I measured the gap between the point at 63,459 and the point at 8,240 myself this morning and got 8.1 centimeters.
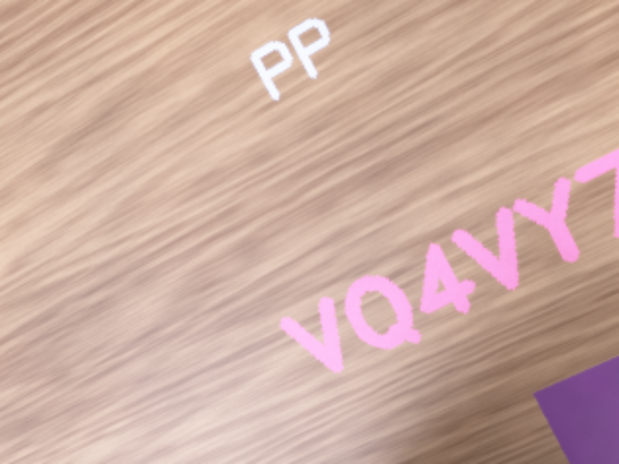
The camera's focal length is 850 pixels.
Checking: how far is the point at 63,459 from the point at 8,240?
8.1 centimeters

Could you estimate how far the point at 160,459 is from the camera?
29.8 centimeters

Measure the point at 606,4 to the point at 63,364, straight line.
20.8 centimeters

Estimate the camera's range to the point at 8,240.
29 centimeters

